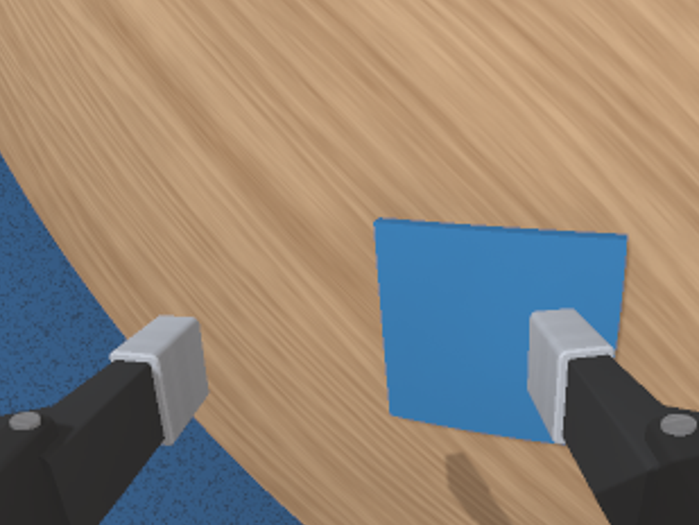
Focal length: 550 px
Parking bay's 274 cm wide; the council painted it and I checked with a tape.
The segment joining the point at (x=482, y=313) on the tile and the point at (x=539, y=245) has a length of 4 cm.
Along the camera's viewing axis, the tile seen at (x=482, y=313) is 22 cm out.
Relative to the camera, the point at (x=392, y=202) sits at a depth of 23 cm.
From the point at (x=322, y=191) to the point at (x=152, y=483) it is 50 cm.
